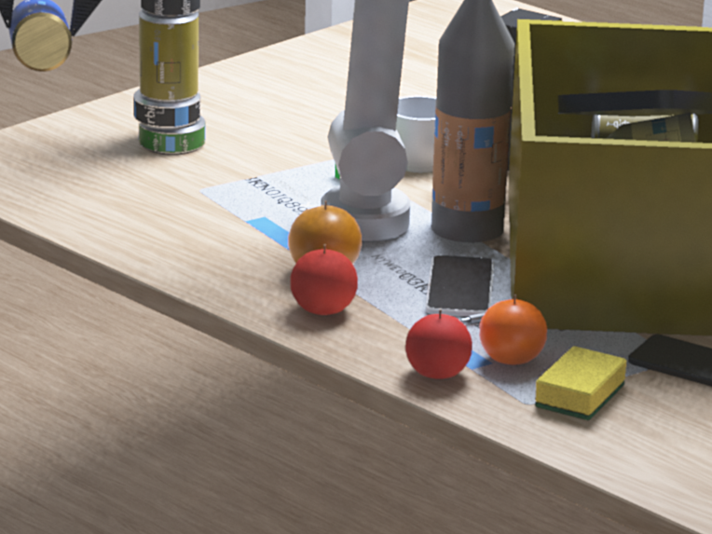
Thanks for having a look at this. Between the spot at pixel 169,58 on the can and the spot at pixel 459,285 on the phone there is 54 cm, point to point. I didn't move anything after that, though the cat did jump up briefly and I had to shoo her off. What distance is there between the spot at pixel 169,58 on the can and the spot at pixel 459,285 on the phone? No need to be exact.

54 cm

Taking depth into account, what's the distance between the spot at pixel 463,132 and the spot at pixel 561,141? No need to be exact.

roughly 26 cm

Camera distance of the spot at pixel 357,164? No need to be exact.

roughly 294 cm

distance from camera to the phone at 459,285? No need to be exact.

roughly 286 cm

